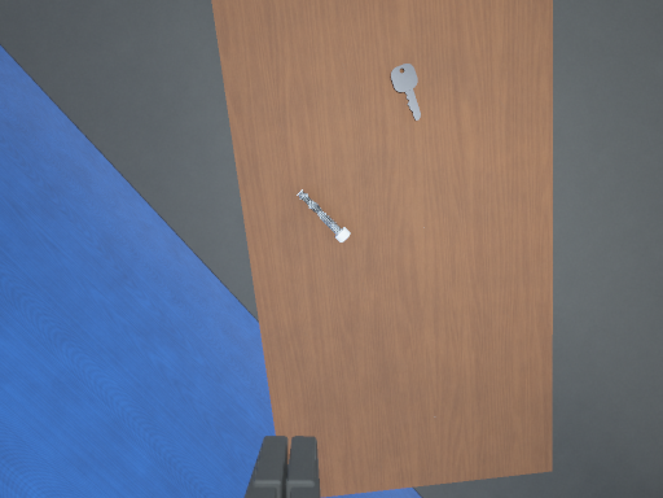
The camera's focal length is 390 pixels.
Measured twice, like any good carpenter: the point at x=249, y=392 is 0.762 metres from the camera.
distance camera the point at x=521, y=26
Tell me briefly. Depth: 0.29 metres.
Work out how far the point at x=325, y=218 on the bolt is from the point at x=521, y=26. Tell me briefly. It comes to 0.202 metres.
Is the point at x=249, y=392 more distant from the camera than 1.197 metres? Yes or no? no
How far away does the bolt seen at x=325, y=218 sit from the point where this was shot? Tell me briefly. 0.304 metres from the camera.
